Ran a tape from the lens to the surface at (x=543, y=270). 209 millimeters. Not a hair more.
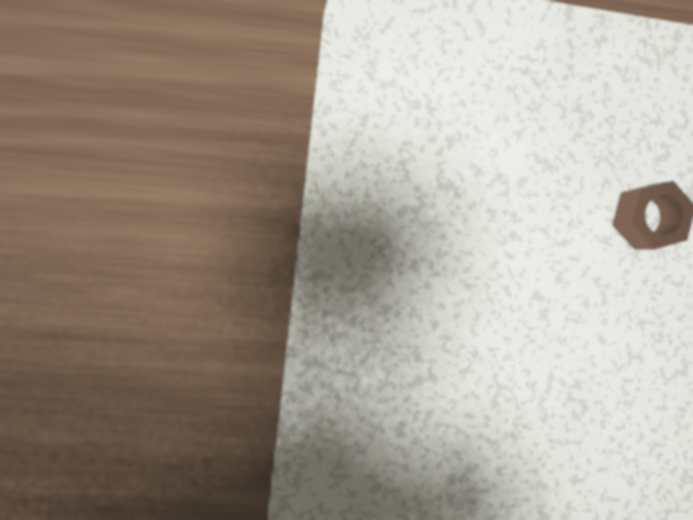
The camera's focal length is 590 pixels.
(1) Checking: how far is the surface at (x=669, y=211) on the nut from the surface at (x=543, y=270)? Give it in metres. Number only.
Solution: 0.048
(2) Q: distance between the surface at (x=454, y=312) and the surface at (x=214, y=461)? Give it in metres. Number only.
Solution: 0.094
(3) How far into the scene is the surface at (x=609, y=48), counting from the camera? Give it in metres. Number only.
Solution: 0.212
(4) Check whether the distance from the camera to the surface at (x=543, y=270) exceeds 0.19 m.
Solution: Yes.
